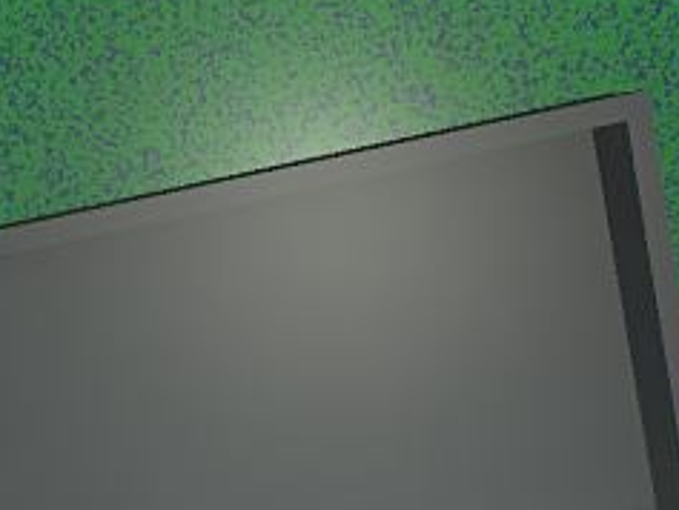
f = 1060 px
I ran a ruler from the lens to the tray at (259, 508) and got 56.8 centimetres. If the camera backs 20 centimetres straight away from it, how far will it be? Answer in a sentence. Going by the figure you gave, it's 76.8 centimetres.
